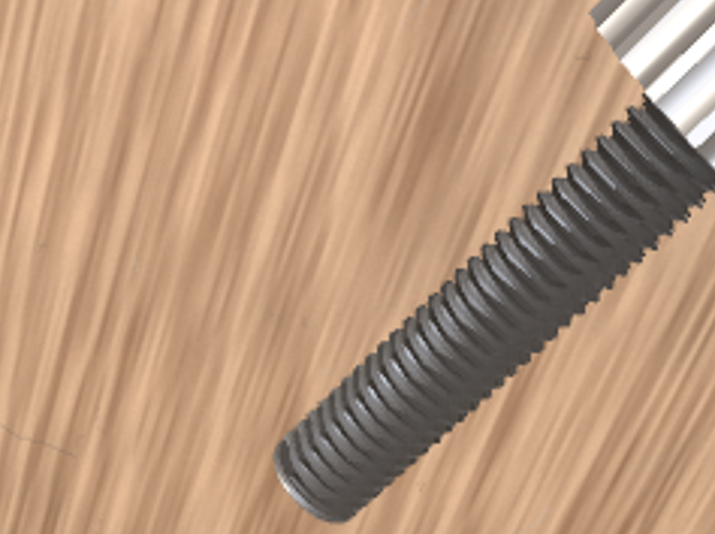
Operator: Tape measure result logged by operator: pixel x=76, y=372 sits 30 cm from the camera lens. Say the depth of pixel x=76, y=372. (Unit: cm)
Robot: 30 cm
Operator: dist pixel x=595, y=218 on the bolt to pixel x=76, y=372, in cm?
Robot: 15 cm
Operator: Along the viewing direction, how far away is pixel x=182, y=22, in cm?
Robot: 26.6 cm
